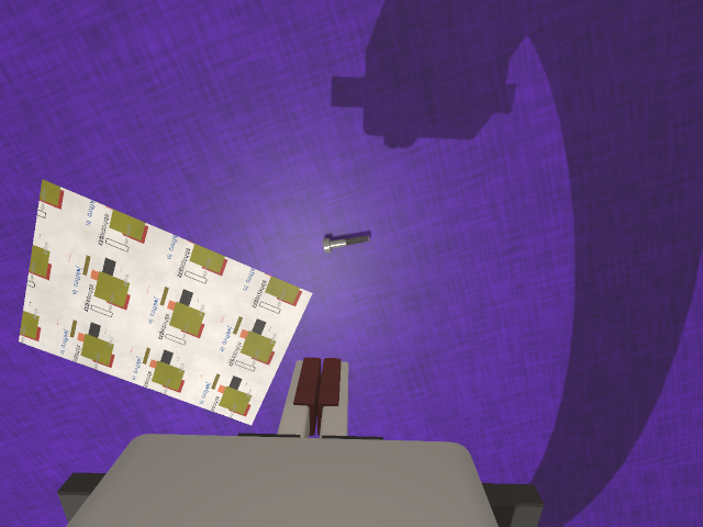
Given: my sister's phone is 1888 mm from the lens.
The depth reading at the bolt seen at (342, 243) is 337 mm.
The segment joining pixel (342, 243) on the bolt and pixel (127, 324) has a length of 274 mm.
